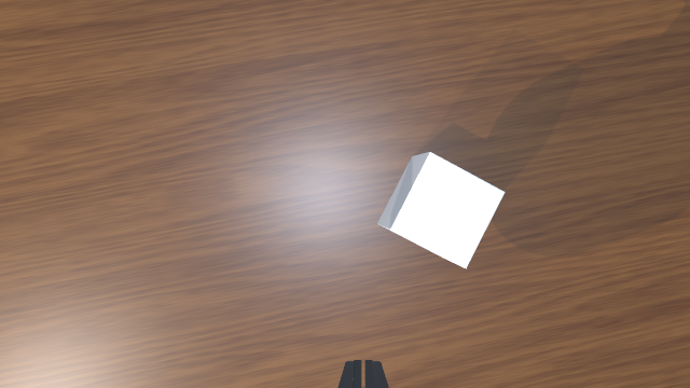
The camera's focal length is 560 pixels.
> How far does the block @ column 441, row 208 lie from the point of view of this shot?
22.5 cm
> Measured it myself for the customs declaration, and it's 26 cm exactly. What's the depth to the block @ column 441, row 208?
26 cm
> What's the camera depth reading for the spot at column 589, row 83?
30.9 cm
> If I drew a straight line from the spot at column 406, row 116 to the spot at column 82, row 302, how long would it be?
19.4 cm
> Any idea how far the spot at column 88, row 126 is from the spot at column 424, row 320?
20.3 cm
